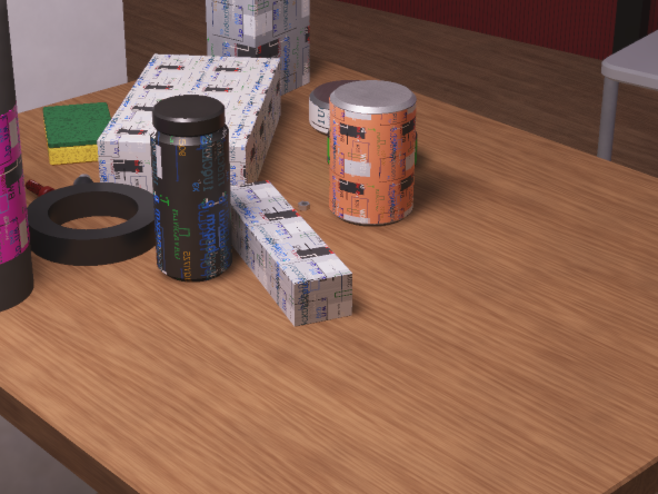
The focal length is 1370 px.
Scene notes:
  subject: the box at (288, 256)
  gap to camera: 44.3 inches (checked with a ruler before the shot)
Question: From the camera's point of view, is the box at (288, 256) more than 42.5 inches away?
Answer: yes

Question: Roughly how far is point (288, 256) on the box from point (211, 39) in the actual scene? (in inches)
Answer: 19.4 inches

